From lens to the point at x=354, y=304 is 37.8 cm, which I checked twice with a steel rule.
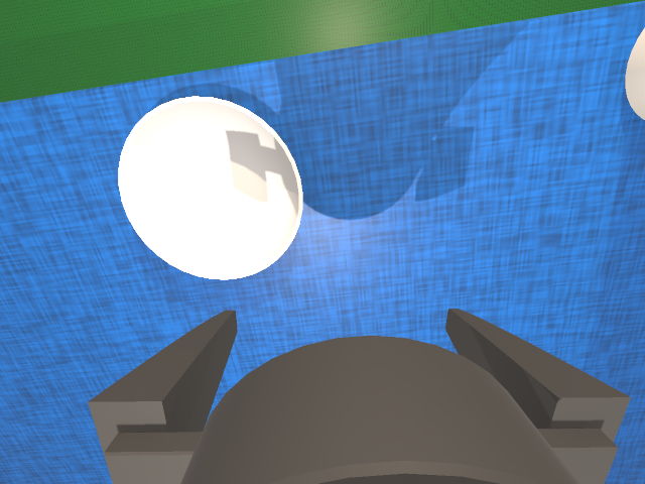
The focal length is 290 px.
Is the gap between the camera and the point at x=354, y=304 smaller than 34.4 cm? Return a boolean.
false
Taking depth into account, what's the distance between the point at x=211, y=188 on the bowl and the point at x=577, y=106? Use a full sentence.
The straight-line distance between the point at x=211, y=188 on the bowl and the point at x=577, y=106 is 39.3 cm.
